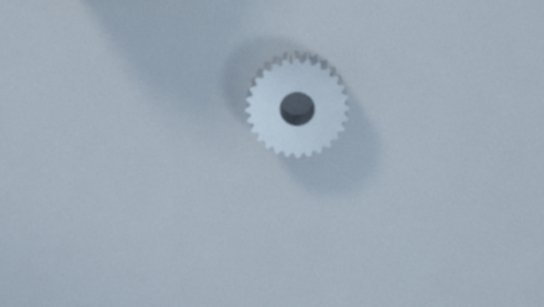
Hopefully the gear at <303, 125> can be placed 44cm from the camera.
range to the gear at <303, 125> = 31.9cm
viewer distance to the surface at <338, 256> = 35.8cm
